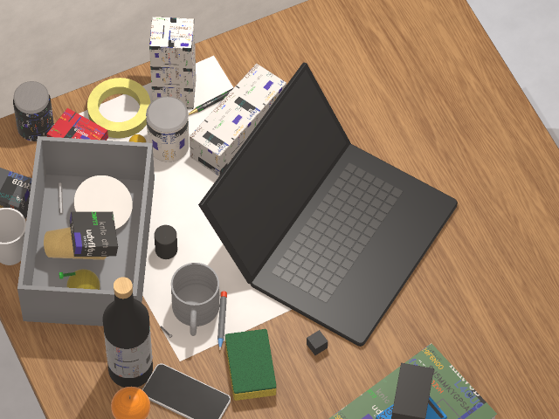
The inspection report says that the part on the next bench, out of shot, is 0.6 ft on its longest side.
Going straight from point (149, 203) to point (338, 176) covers 1.1 ft.
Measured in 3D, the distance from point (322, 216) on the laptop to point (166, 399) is 1.5 ft.
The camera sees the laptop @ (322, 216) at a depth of 13.2 ft.
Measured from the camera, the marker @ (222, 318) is 12.9 ft away.
